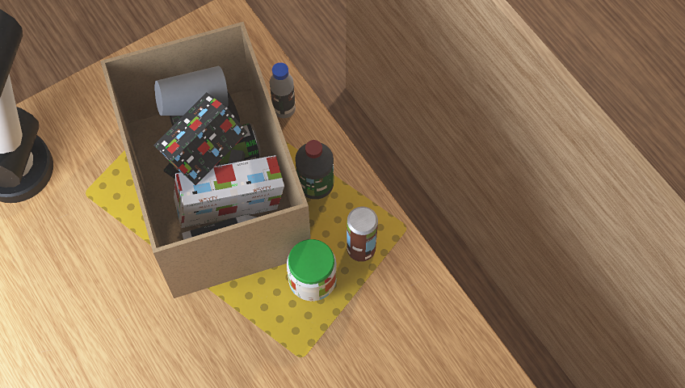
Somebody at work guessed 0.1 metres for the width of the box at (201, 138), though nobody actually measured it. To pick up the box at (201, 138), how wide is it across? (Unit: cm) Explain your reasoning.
Distance from the camera: about 168.4 cm
Endpoints: (173, 165), (229, 110)
Apparent size = sqrt((229 - 173)^2 + (165 - 110)^2) = 78 px
Focal length: about 1020 px
Real size = distance from the camera * apparent size / focal length = 168.4 * 78 / 1020 = 12.9 cm
